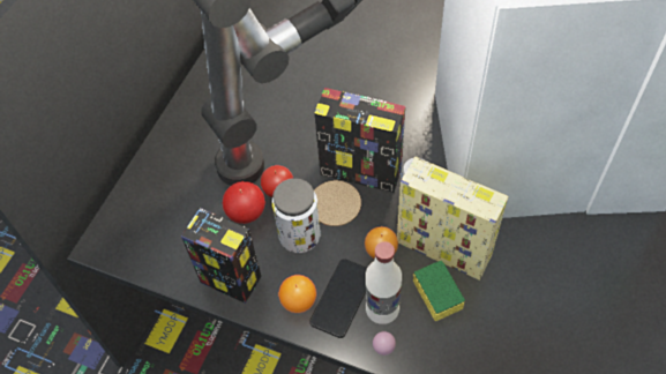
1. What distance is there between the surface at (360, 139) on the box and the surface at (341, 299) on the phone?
0.29 meters
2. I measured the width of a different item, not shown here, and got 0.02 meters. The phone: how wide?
0.07 meters
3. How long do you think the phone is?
0.14 meters
